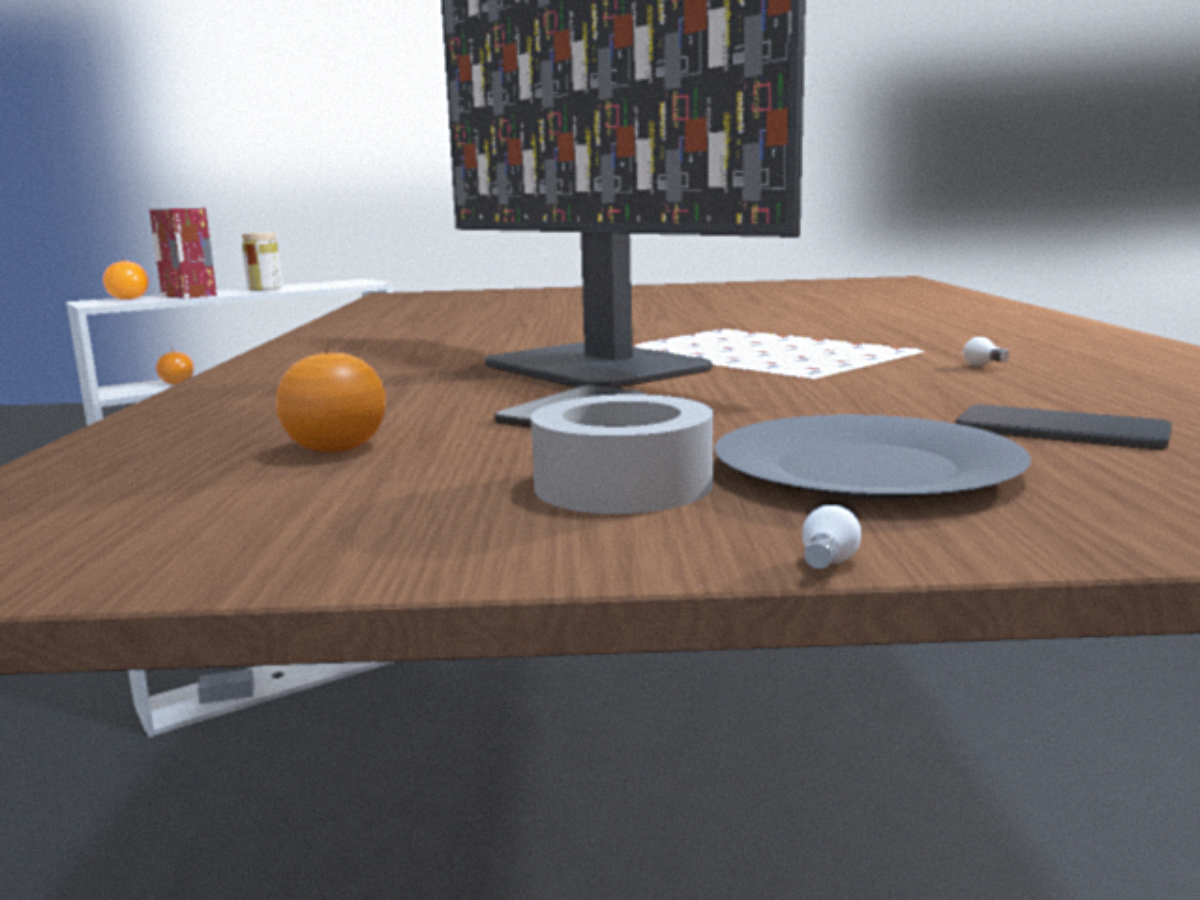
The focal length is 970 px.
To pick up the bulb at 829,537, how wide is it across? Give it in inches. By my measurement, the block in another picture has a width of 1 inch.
1.1 inches.
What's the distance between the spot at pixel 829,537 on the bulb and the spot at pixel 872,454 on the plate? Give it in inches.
8.6 inches.
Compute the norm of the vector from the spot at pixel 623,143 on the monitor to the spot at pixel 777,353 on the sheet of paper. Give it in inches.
12.1 inches.
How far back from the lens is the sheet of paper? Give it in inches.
43.9 inches.
